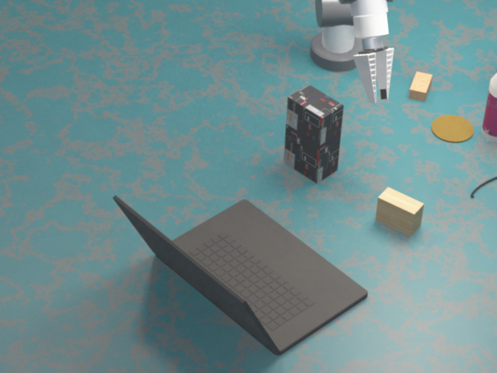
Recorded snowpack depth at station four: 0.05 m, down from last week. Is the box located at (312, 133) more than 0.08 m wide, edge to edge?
yes

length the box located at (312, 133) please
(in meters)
~0.19 m

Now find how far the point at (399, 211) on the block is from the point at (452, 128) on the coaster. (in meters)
~0.36 m

